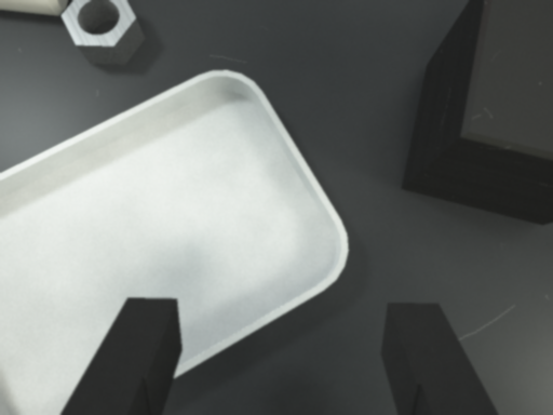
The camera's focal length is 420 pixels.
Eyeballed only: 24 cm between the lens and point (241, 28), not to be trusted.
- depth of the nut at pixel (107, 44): 17 cm
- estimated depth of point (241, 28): 18 cm
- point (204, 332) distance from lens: 15 cm
